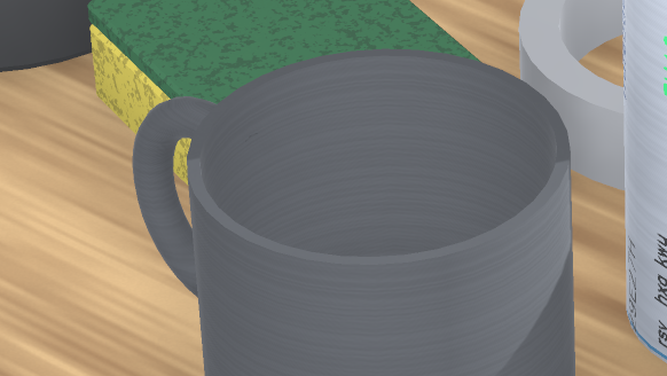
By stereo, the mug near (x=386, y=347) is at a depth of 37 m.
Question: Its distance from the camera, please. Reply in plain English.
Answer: That 37 m doesn't fit this picture. I'd estimate 37.3 inches.

